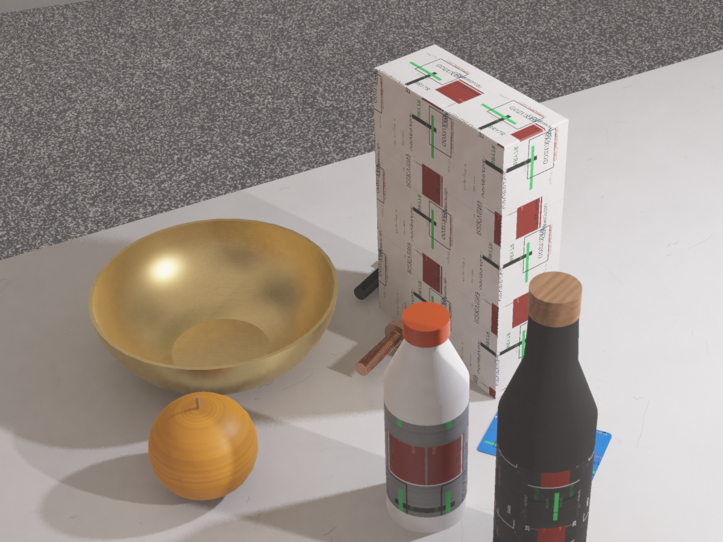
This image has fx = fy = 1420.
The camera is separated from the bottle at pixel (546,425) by 0.829m.
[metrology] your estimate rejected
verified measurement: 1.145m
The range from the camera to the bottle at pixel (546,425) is 1.145m.
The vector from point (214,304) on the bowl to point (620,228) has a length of 0.501m.
